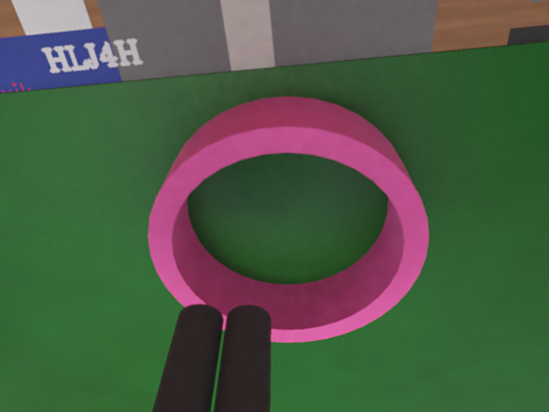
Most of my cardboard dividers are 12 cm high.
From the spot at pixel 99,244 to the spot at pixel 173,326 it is 6 cm.
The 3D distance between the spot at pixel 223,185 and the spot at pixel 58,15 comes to 7 cm.
